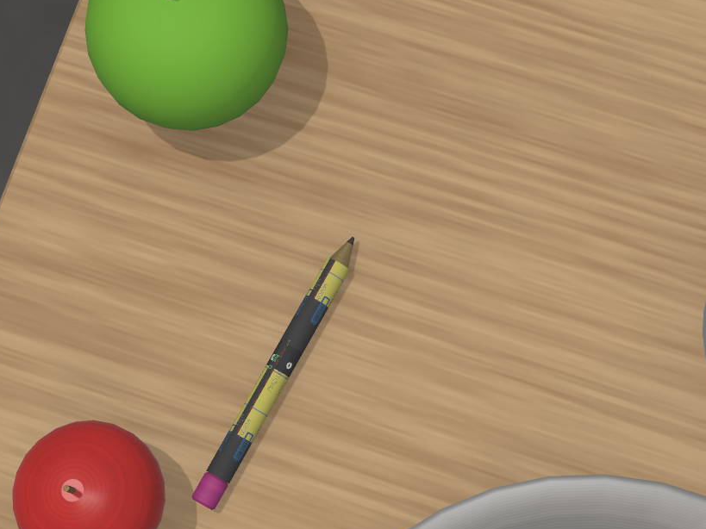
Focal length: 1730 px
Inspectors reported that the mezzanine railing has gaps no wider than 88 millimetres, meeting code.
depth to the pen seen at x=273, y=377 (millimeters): 705
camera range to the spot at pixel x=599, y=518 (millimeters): 679
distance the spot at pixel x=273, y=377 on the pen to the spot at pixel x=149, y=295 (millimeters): 67
